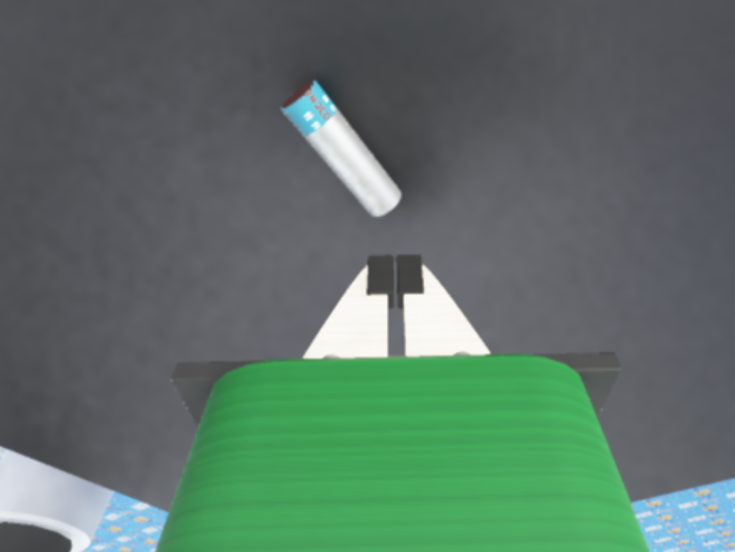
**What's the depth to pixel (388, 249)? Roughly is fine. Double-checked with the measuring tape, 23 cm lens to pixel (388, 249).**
23 cm

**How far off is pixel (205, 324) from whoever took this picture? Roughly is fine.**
28 cm

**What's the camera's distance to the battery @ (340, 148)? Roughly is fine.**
17 cm

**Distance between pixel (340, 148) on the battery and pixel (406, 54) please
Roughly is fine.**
4 cm

